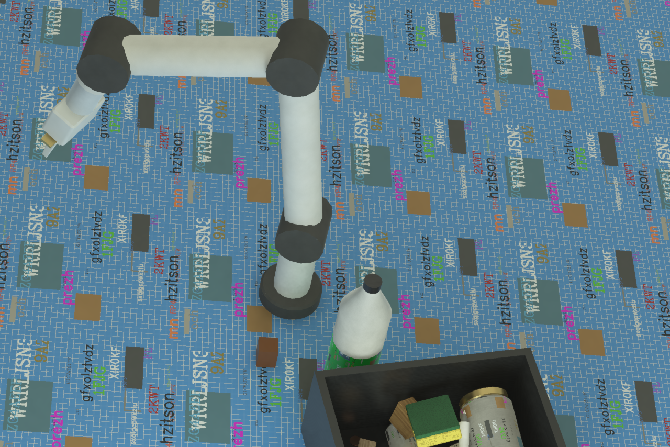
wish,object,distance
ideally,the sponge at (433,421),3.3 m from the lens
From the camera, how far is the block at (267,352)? 3.53 m
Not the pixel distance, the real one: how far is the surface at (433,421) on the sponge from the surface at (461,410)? 0.08 m
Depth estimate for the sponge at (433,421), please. 3.33 m
